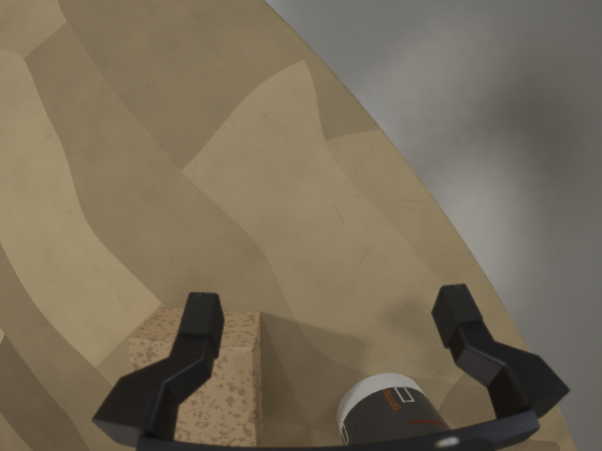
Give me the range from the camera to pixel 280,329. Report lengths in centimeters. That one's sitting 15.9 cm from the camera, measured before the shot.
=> 15.9cm.
